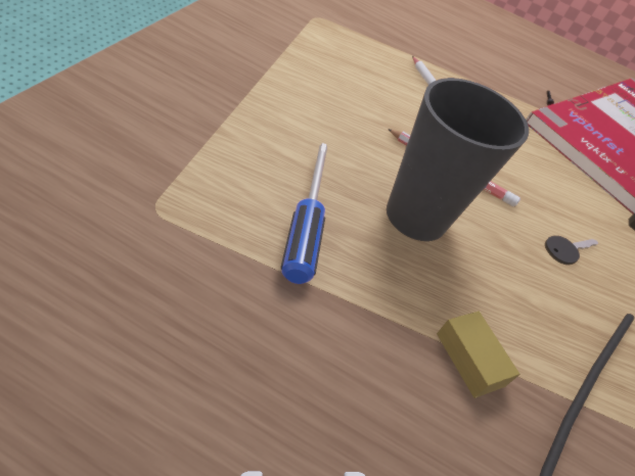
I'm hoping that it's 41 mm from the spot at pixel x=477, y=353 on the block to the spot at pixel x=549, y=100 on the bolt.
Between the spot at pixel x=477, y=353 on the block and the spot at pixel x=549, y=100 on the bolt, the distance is 370 mm.
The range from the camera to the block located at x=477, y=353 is 324 mm.
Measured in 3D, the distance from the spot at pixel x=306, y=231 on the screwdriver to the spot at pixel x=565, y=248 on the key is 224 mm.
